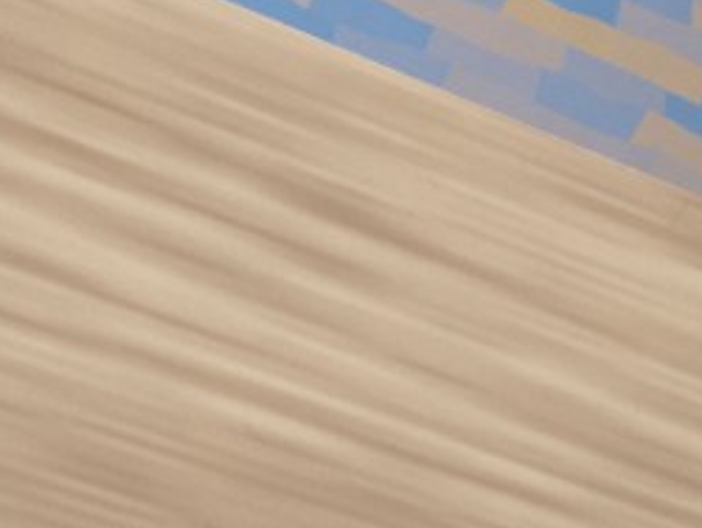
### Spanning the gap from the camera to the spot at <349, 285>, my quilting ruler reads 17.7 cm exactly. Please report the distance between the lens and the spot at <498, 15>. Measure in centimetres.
98.3

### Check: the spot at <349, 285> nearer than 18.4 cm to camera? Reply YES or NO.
YES

